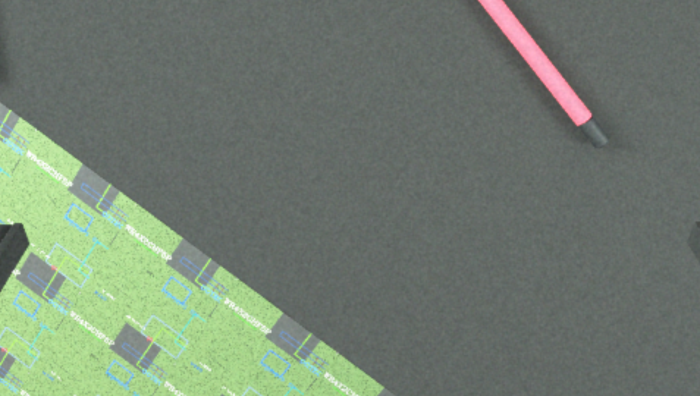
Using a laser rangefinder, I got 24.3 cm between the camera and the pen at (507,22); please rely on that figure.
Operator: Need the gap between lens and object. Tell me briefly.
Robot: It's 24.3 cm, as stated.
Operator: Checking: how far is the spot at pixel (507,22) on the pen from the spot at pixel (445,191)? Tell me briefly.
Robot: 7.1 cm
